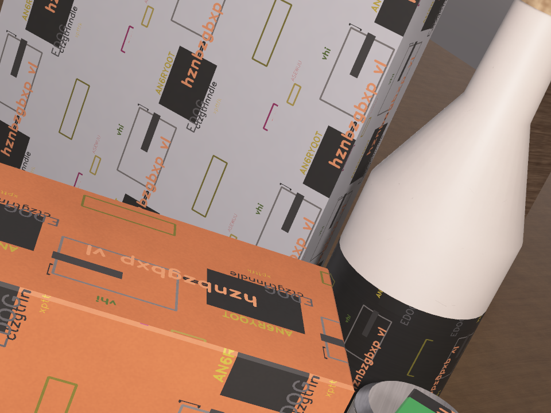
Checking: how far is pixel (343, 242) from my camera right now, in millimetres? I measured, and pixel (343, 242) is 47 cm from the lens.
470 mm.
